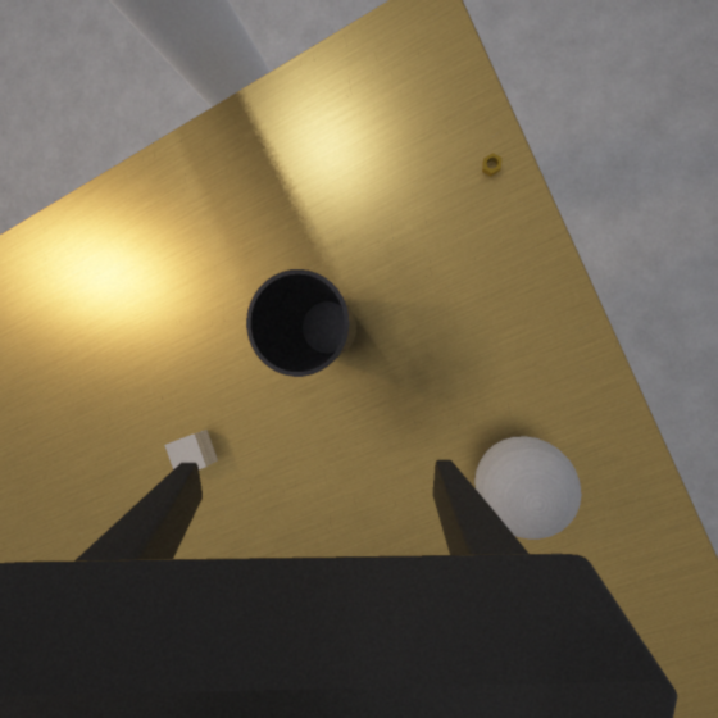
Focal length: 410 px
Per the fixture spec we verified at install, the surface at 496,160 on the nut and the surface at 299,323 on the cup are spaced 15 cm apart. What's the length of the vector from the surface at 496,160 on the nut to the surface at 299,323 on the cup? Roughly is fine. 15 cm
